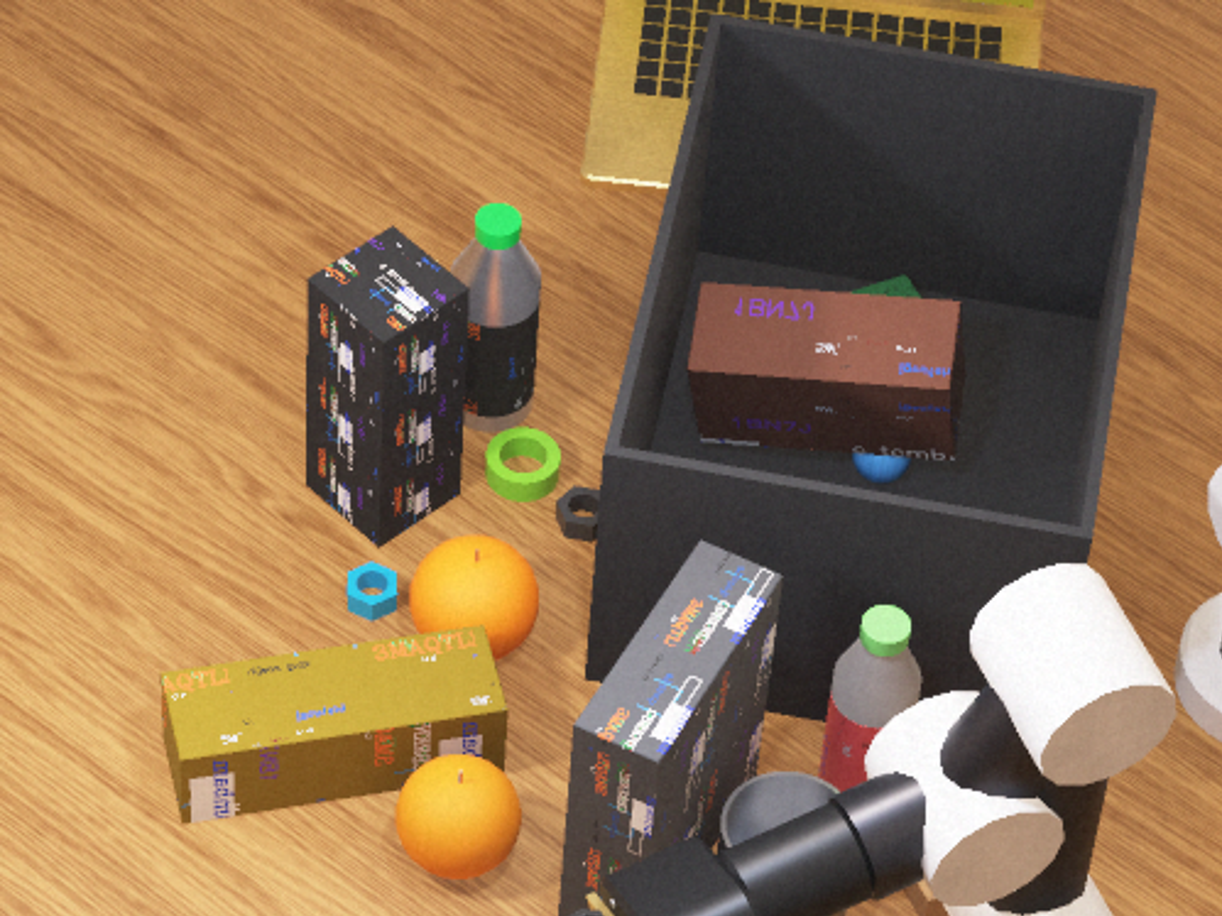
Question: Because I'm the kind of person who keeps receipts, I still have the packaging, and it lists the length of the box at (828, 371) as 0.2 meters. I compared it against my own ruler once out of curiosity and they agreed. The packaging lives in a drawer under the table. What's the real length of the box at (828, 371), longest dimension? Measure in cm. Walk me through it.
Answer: Real span ≈ 20.0 cm (as stated)
So the length is 20.0 cm.
